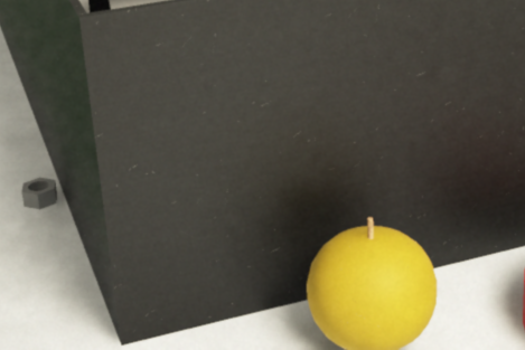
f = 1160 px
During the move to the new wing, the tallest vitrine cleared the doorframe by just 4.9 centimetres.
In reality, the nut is 2 centimetres wide.
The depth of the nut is 68.9 centimetres.
